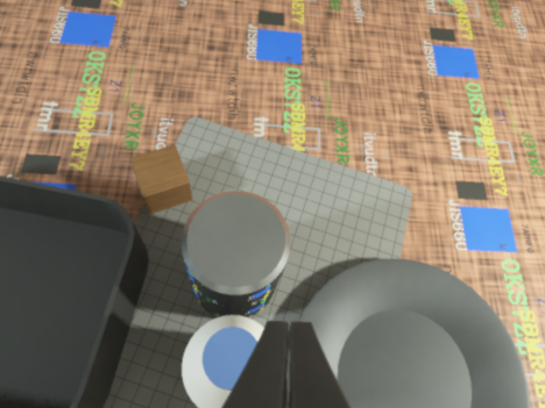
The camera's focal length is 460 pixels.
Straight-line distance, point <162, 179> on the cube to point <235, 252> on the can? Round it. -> Around 13 centimetres
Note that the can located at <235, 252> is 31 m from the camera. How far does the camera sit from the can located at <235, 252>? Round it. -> 31 m can't be right. It looks like about 31 centimetres.
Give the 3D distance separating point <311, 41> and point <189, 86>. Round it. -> Around 16 centimetres
